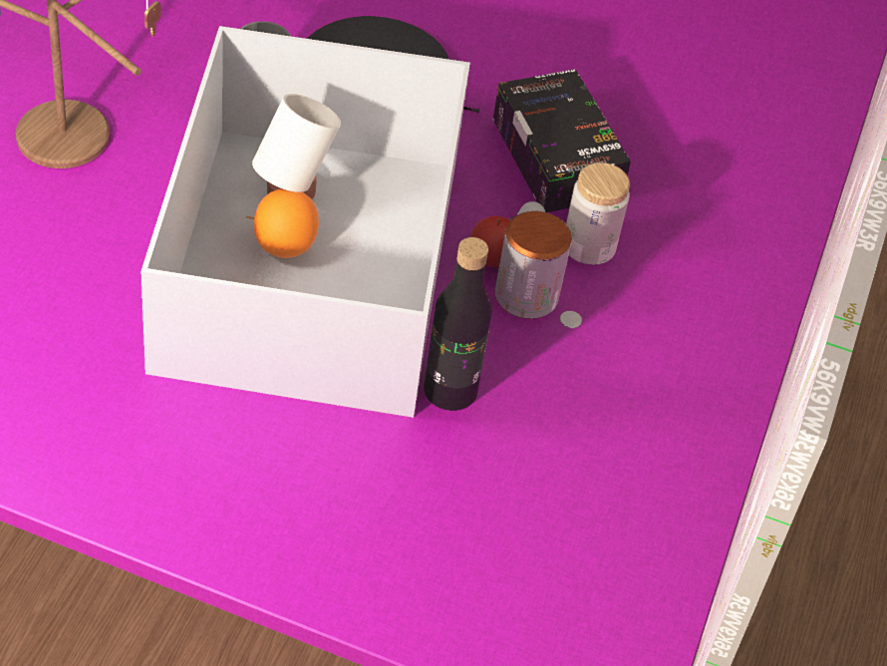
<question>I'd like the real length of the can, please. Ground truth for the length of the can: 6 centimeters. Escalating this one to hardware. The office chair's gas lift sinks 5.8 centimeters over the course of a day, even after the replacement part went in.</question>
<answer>It's 6 centimeters long.</answer>
